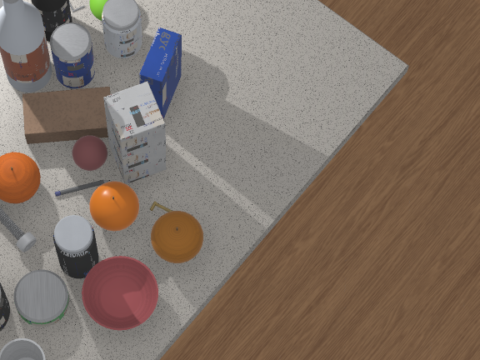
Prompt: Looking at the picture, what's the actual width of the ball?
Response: The ball: about 0.05 m.

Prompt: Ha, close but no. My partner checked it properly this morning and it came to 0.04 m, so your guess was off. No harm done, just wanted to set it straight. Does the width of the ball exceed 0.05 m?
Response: no

